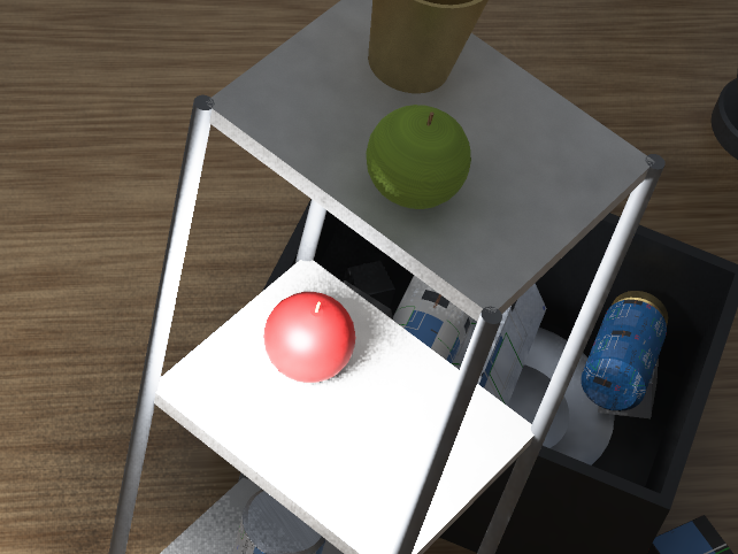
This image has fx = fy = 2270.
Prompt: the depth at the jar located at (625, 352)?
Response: approx. 2.07 meters

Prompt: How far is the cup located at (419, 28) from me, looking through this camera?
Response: approx. 1.46 meters

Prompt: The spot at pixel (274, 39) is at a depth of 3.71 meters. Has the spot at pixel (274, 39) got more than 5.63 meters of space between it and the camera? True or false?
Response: false

